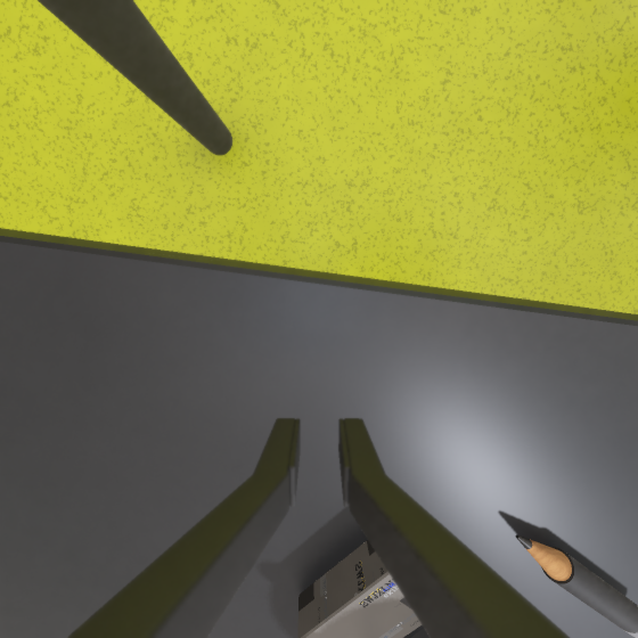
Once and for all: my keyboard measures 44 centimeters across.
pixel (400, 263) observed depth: 106 centimeters
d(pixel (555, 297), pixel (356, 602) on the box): 134 centimeters
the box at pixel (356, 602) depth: 14 centimeters
